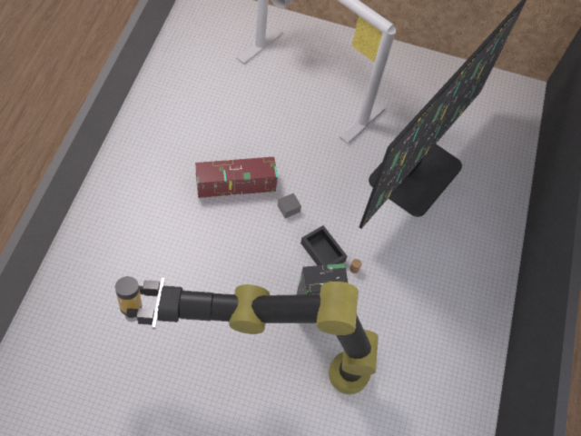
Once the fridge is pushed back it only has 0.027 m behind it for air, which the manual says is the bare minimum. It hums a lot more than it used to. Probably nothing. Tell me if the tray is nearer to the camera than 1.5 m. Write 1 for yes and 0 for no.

0

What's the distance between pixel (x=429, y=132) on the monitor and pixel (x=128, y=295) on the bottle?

0.8 m

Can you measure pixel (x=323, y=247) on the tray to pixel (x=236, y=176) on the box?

0.3 m

